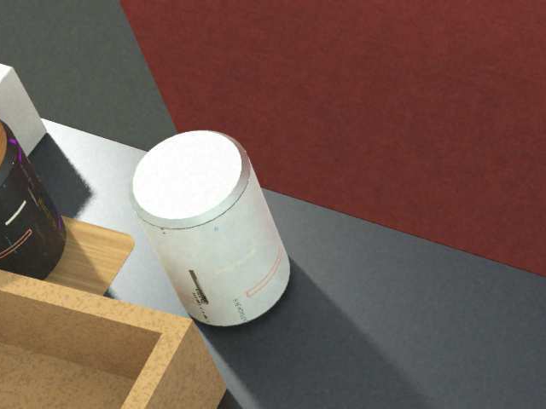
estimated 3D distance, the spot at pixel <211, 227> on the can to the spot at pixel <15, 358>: 18 cm
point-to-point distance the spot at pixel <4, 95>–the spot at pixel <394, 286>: 31 cm
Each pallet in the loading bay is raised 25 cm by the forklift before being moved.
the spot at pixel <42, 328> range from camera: 90 cm
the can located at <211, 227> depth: 84 cm
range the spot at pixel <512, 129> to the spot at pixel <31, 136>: 49 cm
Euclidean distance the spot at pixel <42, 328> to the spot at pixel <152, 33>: 70 cm
